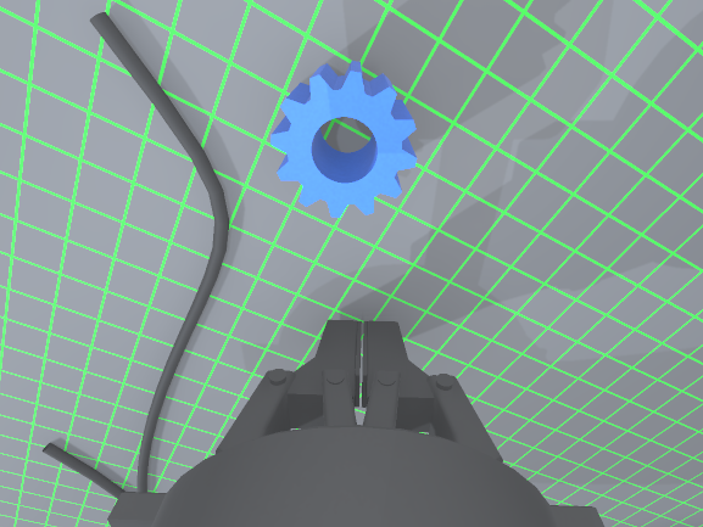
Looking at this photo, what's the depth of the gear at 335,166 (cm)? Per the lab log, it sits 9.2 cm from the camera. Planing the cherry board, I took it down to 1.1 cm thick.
You said it's 9.2 cm.
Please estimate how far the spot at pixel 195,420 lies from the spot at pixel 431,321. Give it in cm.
10.2 cm
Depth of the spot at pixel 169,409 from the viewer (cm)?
The depth is 15.6 cm.
